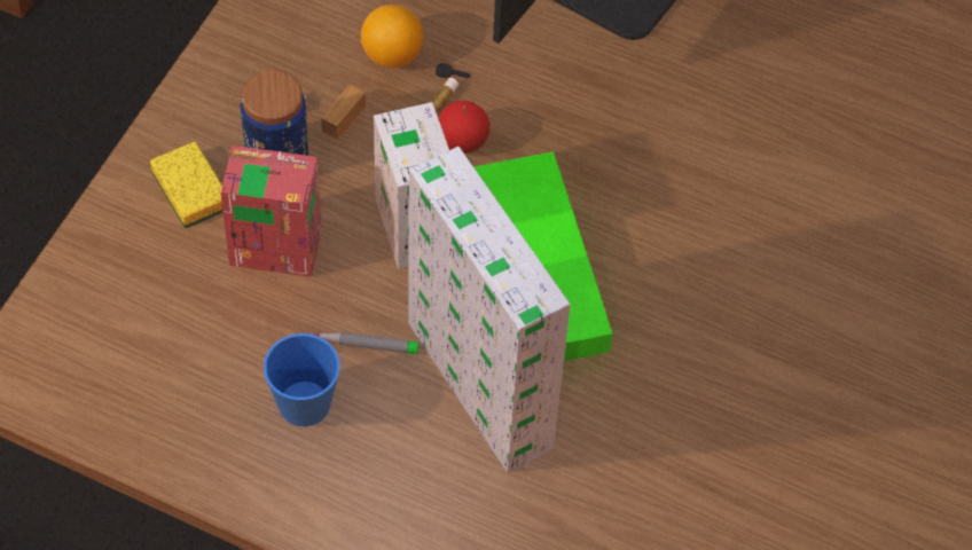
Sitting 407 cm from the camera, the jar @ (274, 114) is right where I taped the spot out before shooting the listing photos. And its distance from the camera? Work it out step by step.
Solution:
Distance from the camera = 407.0 cm (given)
There's nothing to calculate: the depth is 407.0 cm.
